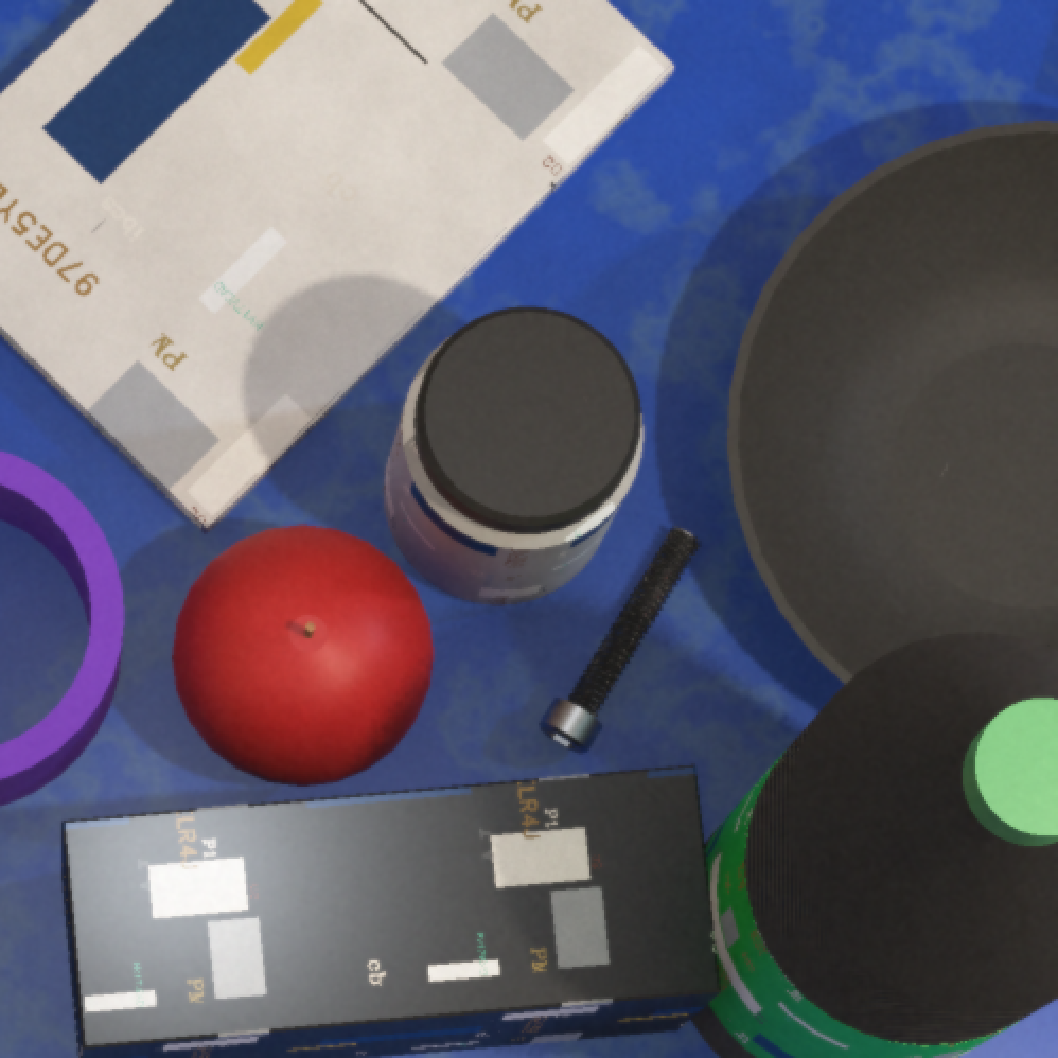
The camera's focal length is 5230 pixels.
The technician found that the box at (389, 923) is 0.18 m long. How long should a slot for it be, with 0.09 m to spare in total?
0.27 m
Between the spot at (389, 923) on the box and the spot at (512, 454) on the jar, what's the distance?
approximately 0.14 m
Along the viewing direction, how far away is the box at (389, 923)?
approximately 1.46 m
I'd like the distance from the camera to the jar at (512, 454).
approximately 1.47 m
